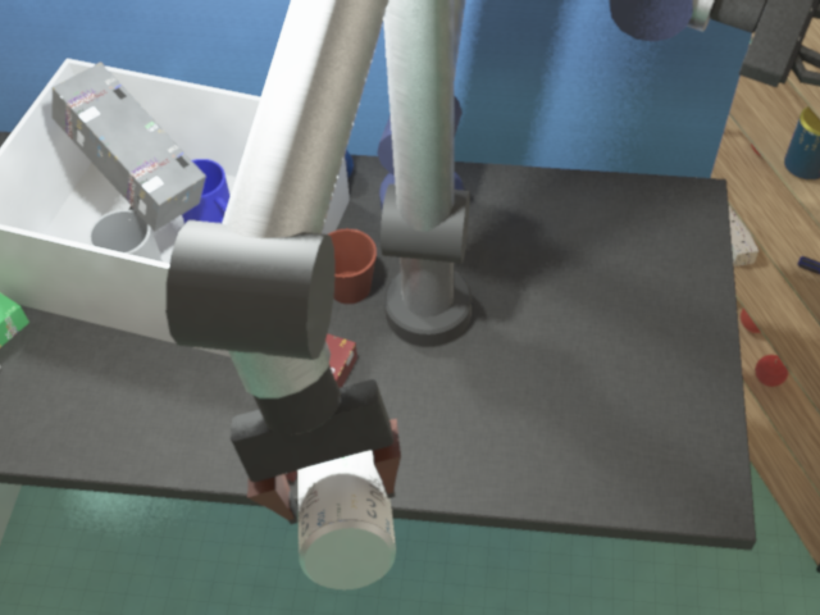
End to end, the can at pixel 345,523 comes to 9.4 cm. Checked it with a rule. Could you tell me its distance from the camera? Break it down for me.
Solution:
Actual size ~ 9.4 cm, as given
Opposite edges: (336, 460), (351, 589)
Apparent size = sqrt((351 - 336)**2 + (589 - 460)**2) = 130 px
Focal length ~ 1050 px
Depth = focal length * actual size / apparent size = 1050 * 9.4 / 130 = 75.9 cm
